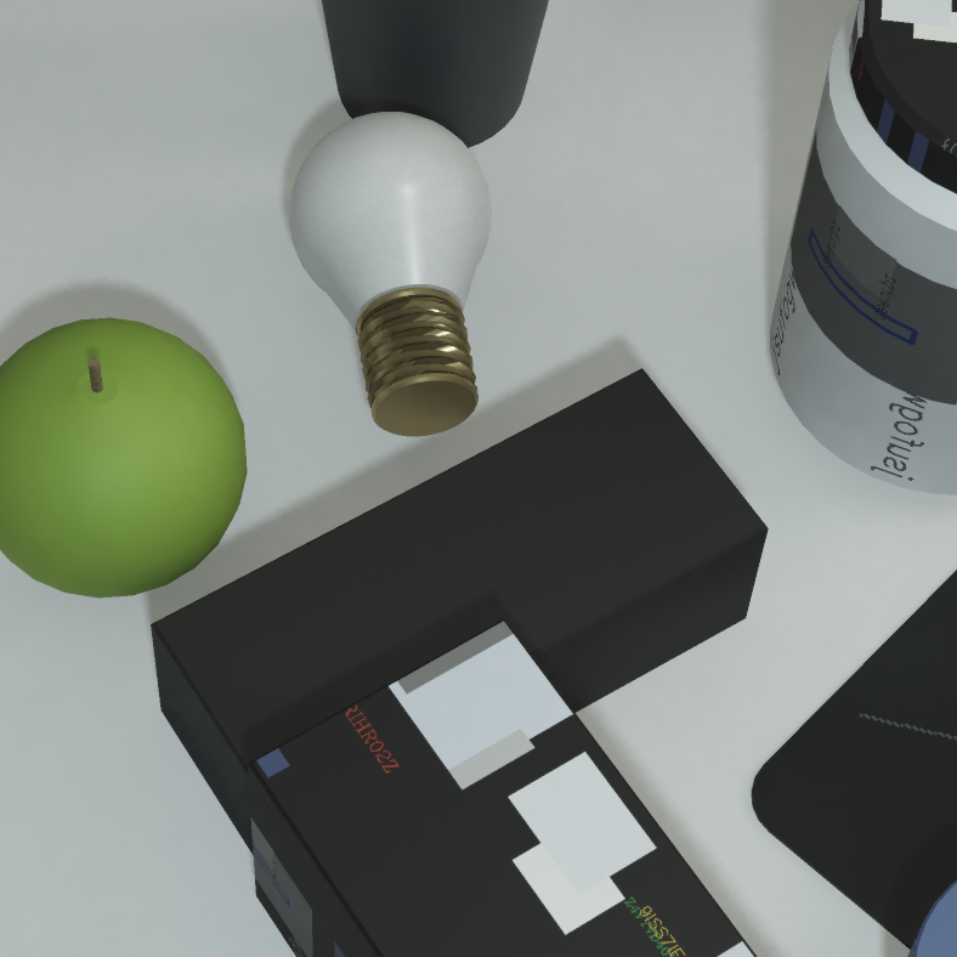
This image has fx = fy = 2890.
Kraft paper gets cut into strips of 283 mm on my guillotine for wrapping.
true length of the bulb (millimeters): 75
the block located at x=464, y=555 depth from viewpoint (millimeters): 625
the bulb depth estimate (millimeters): 670
